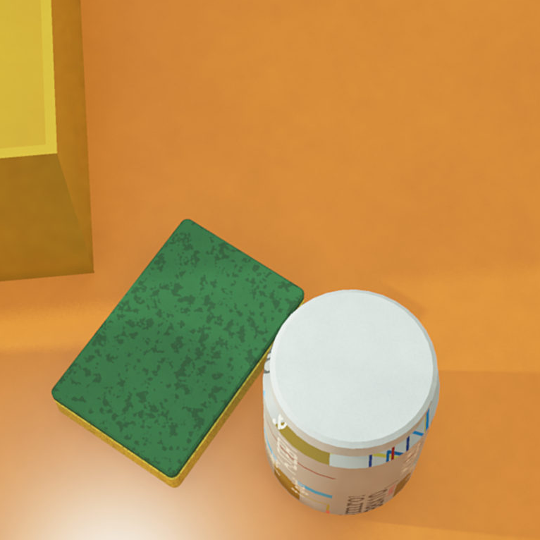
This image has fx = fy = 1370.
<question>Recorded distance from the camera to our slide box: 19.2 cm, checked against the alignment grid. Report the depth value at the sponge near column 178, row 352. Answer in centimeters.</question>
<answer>60.2 centimeters.</answer>
